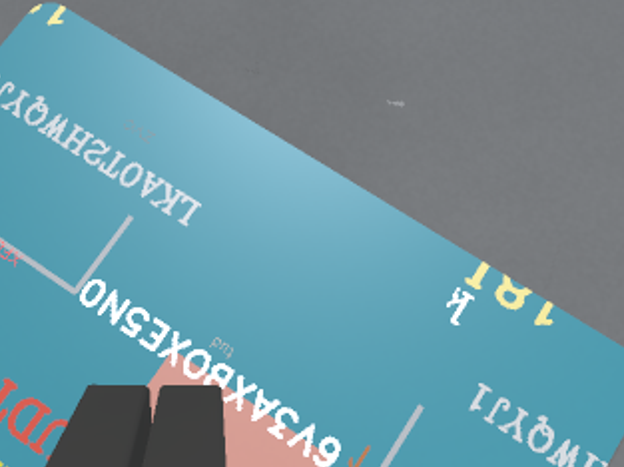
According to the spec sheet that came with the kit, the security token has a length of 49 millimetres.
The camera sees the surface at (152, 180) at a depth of 140 millimetres.
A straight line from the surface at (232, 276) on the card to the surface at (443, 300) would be 24 millimetres long.
